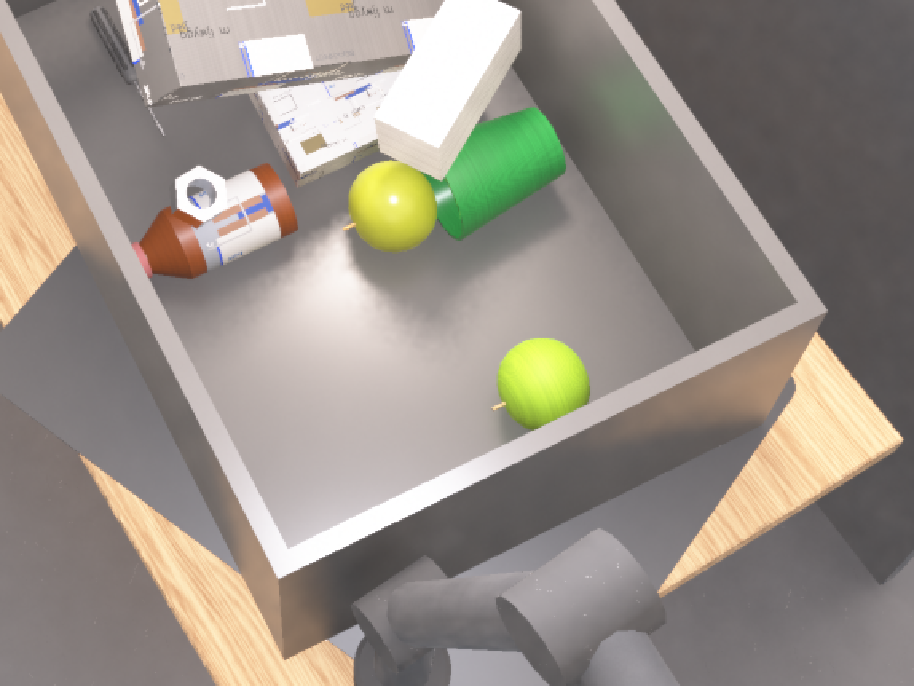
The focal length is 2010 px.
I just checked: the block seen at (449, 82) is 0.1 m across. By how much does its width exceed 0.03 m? 0.07 m
